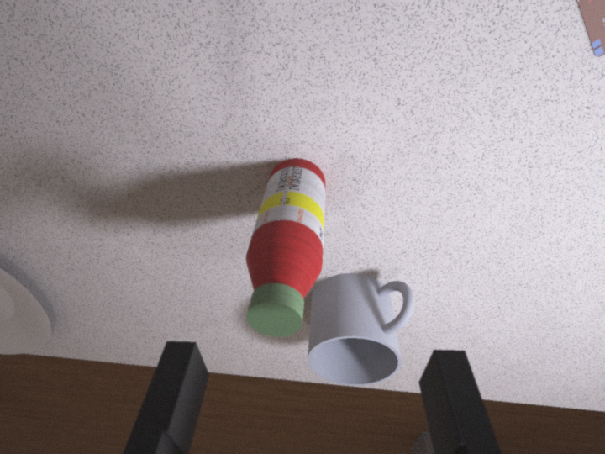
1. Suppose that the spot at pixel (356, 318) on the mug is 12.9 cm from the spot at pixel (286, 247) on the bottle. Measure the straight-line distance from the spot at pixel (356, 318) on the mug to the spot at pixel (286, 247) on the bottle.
12.9 cm
